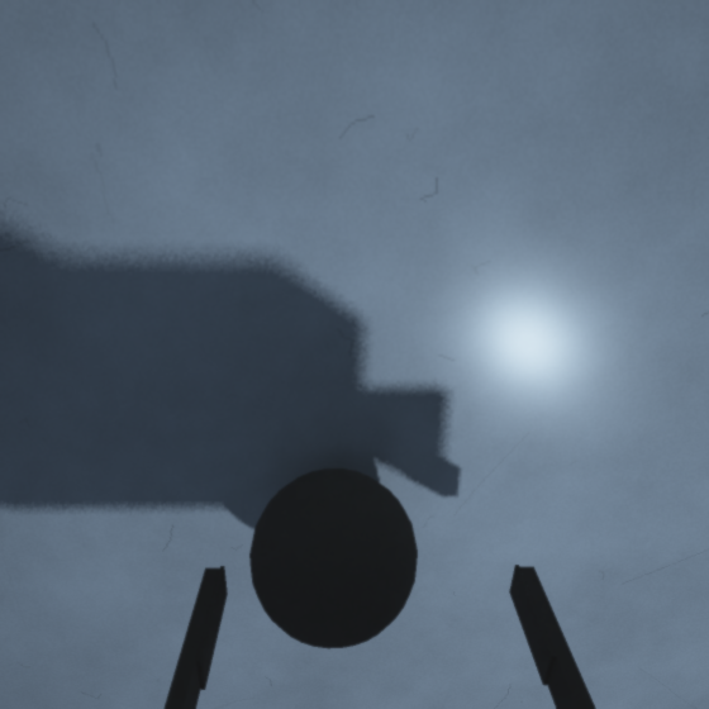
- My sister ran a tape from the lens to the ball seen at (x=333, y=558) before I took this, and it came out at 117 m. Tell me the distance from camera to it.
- About 117 millimeters, going by the photo. Is 117 m a typo?
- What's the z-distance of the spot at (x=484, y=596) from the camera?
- It's roughly 178 millimeters from the lens.
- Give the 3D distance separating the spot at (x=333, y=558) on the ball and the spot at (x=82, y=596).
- approx 106 millimeters
